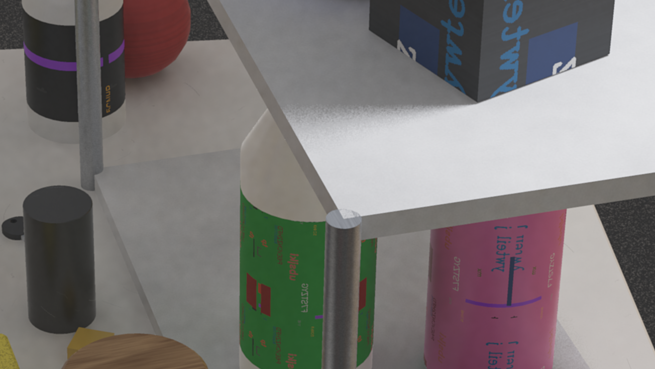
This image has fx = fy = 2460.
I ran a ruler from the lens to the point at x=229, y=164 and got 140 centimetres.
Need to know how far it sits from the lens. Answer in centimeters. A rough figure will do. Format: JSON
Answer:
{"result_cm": 140}
